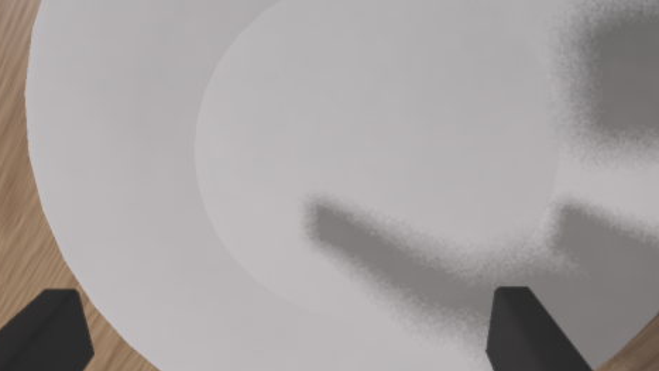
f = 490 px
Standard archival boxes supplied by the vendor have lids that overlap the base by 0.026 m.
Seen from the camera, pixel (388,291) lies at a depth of 0.2 m.
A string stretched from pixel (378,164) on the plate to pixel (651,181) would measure 0.094 m.
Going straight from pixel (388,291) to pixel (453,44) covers 0.098 m.
